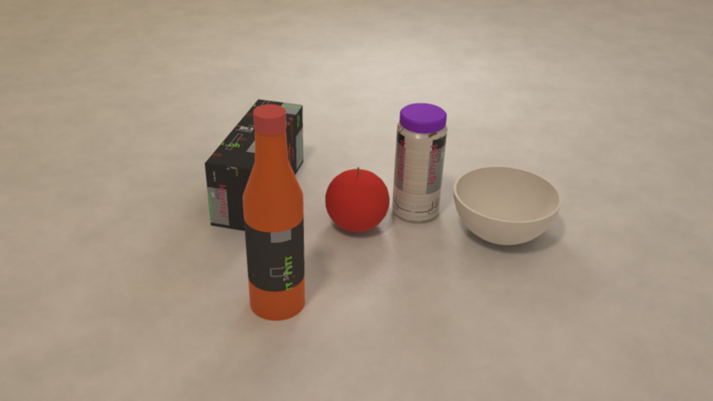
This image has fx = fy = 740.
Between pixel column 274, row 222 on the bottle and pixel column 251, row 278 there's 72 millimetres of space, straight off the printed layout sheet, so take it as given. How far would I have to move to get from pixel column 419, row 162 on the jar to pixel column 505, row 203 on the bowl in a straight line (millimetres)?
125 millimetres
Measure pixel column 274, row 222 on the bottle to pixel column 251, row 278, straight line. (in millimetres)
72 millimetres
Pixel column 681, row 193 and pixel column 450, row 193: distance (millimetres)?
271 millimetres
